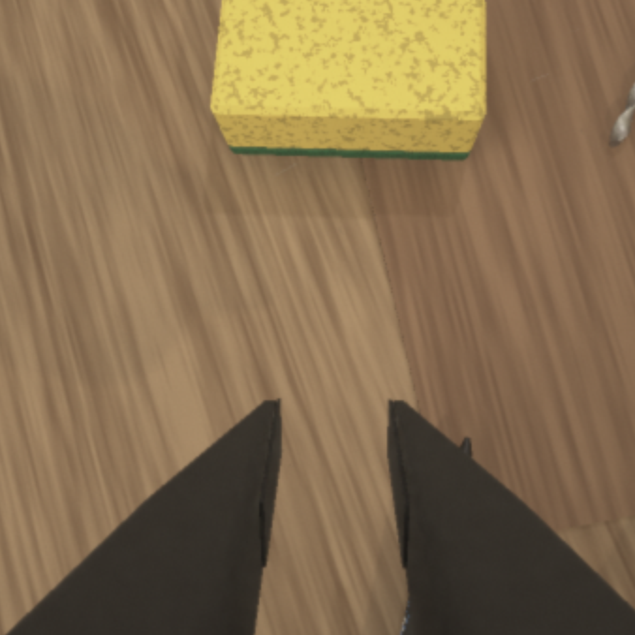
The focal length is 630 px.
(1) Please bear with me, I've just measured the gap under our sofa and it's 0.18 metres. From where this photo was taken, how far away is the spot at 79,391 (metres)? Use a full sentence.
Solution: In camera coordinates, the spot at 79,391 has a depth of 0.217 metres.
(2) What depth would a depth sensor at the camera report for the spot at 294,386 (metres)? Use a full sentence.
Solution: Relative to the camera, the spot at 294,386 sits at a depth of 0.212 metres.
